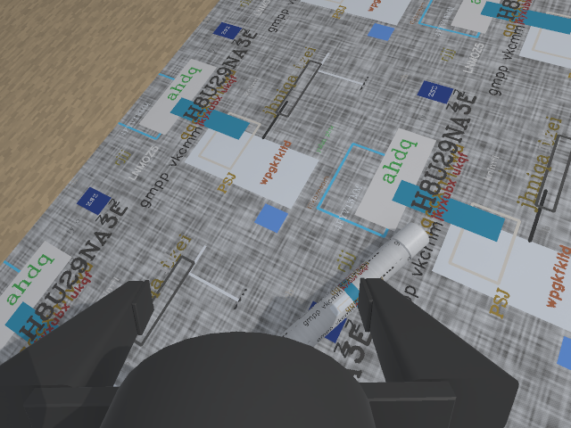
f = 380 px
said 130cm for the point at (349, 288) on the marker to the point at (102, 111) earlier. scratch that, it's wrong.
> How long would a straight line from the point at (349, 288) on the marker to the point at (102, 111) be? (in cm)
About 164.6cm.
